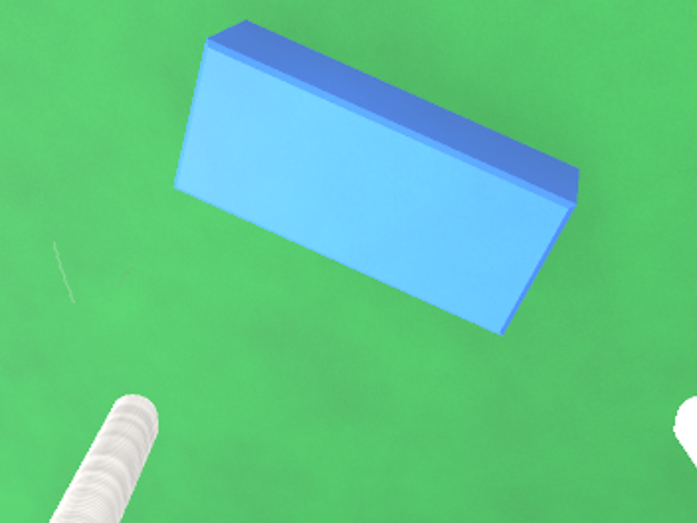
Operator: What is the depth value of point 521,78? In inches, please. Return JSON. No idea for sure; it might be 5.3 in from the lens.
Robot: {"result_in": 7.2}
